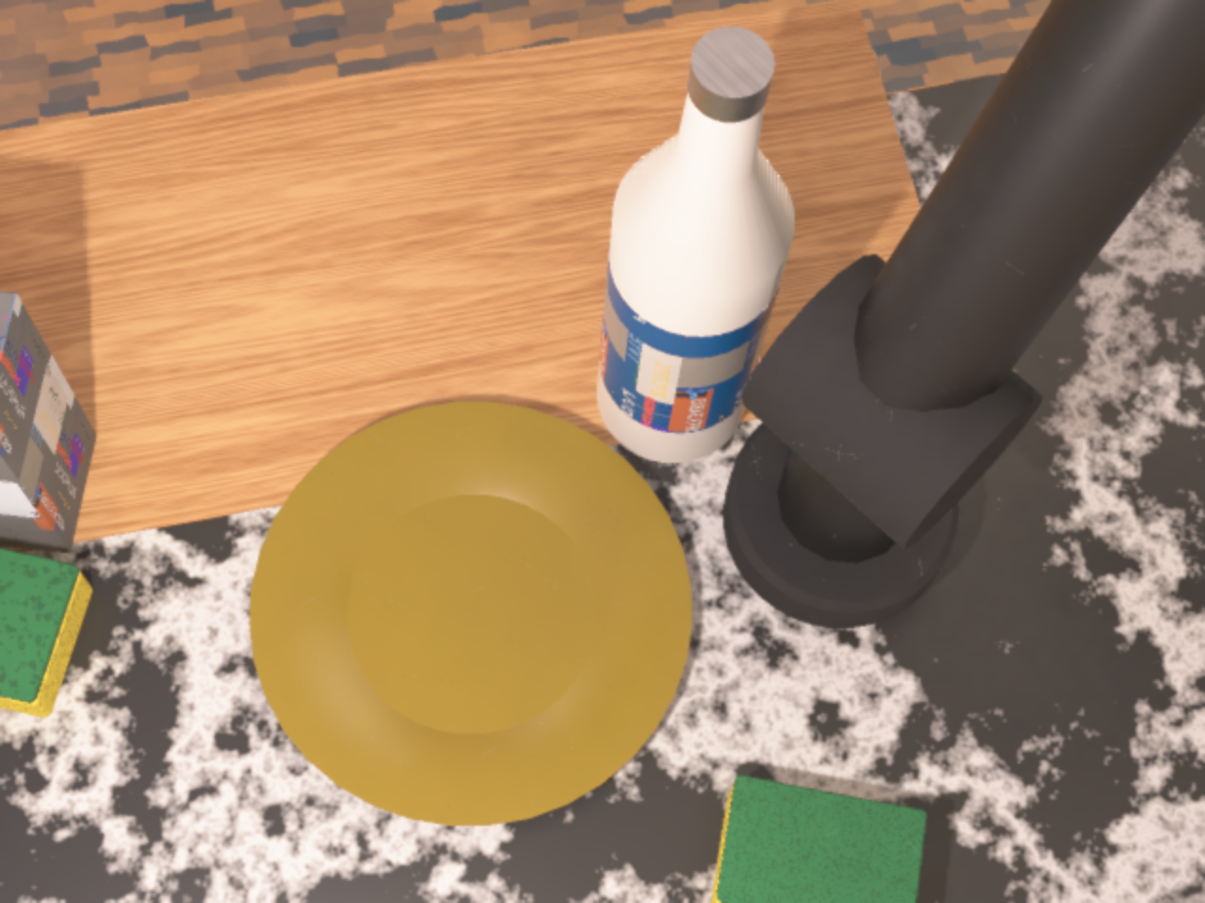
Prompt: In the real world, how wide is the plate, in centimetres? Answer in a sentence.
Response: For the plate, the width is 21cm.

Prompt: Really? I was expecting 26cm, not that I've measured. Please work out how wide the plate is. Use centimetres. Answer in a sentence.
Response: Measured across, the plate comes to 21cm.

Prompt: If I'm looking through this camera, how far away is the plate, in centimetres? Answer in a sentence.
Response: The z-distance from the camera to the plate is 90cm.

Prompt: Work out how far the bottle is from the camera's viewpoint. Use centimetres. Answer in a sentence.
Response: Along the camera's viewing axis, the bottle is 75.1cm out.

